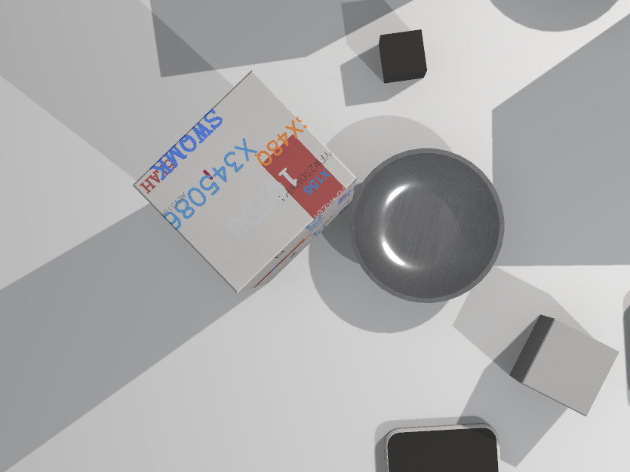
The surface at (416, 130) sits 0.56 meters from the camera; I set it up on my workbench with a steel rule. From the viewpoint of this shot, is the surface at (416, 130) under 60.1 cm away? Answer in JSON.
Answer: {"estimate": true}
